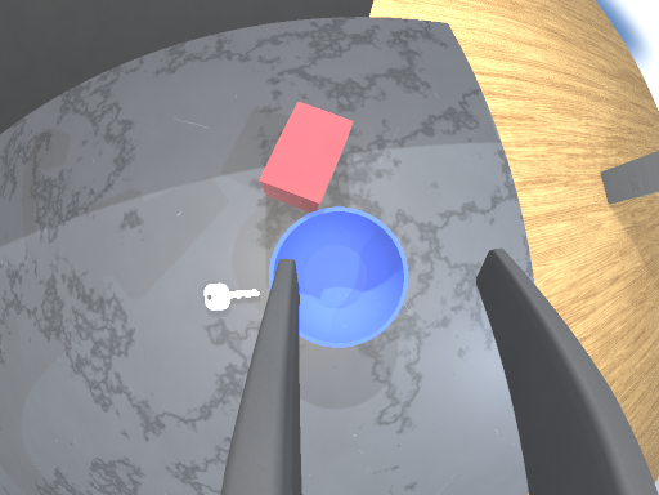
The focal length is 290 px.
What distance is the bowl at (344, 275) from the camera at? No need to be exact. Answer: 22 cm
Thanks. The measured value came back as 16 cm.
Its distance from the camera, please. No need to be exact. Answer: 16 cm
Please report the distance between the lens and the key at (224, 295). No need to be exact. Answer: 15 cm
